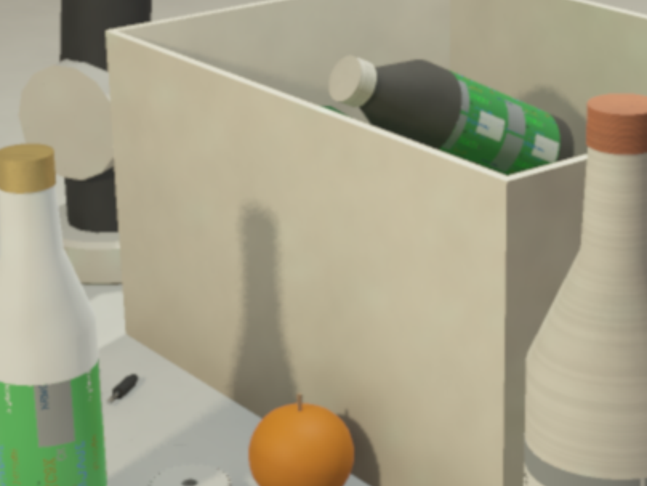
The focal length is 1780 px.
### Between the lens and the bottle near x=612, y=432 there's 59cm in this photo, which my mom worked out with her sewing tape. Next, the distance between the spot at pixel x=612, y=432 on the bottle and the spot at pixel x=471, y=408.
approx. 17.8cm

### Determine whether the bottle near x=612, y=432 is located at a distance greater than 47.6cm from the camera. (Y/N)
Y

